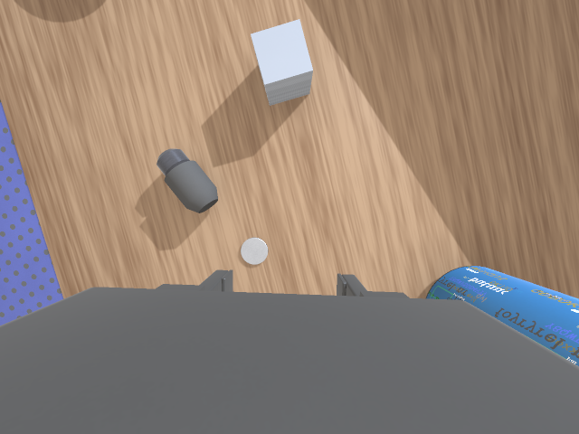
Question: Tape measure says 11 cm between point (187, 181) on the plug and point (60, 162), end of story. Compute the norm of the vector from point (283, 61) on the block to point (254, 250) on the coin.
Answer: Around 12 cm

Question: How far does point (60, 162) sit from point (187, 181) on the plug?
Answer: 11 cm

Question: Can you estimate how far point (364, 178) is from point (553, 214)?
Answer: Around 14 cm

